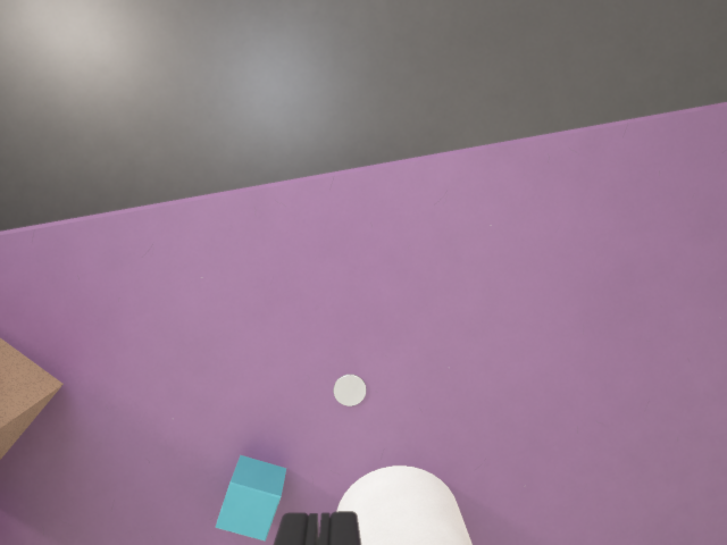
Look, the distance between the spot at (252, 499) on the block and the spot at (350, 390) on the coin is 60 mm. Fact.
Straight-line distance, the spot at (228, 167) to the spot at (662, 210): 738 mm.
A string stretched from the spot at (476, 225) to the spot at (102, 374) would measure 176 mm.
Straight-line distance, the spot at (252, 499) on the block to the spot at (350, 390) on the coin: 60 mm.
